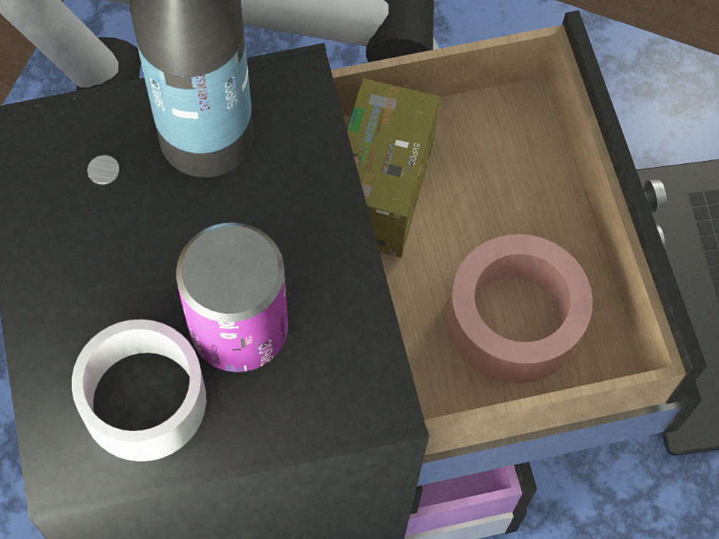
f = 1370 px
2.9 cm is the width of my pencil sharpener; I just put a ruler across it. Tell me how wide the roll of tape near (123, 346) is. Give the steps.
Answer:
Distance from the camera ~ 96.6 cm
Edge pixels: (76, 406), (202, 374)
Span in the image = sqrt((202 - 76)**2 + (406 - 374)**2) = 130 px
True span = distance from the camera * span in the image / focal length = 96.6 * 130 / 1370 = 9.2 cm
